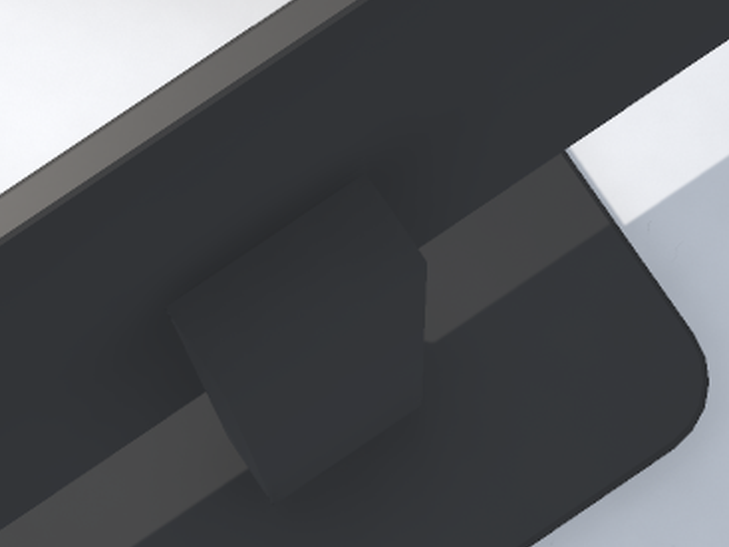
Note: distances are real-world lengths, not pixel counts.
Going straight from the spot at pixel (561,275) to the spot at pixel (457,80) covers 29.7 cm.
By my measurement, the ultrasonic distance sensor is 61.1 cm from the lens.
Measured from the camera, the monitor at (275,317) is 74.3 cm away.
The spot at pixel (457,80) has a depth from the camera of 72.6 cm.
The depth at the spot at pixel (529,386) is 101.2 cm.
